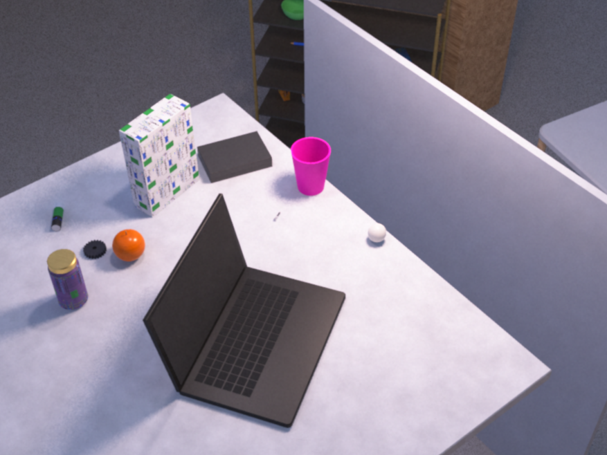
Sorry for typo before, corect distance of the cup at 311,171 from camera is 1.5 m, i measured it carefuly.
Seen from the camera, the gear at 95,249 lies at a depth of 1.5 m.
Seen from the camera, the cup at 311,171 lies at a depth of 1.5 m.
